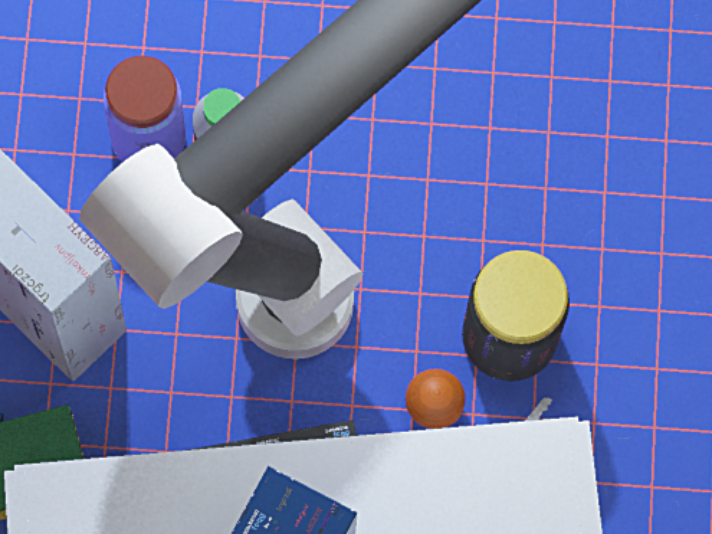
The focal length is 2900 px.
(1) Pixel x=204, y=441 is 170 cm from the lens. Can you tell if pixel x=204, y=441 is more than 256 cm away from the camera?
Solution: No.
